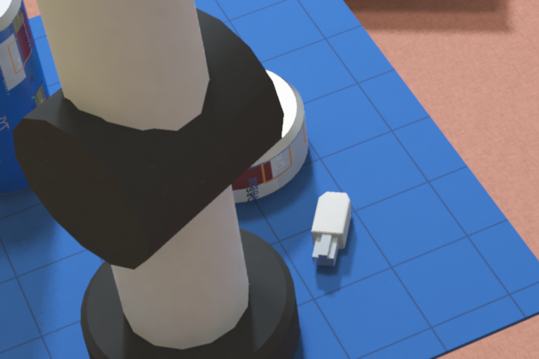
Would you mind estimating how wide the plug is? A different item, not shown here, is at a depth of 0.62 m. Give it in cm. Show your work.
Depth ≈ 86.6 cm
Endpoints: (313, 225), (347, 232)
Size in pixels = √((347 - 313)² + (232 - 225)²) = 35 px
Focal length ≈ 1600 px
Actual size = depth × size in pixels / focal length = 86.6 × 35 / 1600 = 1.9 cm
